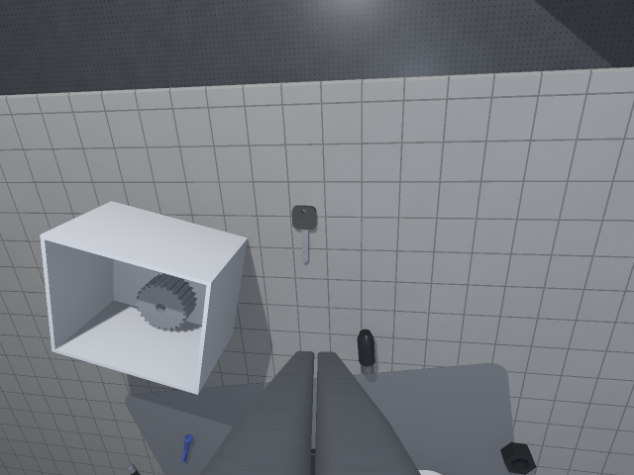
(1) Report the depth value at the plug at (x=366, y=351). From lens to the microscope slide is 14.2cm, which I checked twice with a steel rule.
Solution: About 34cm.
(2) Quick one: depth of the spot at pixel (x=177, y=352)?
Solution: About 33.6cm.
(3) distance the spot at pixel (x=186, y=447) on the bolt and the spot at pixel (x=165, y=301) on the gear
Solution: About 21.6cm.
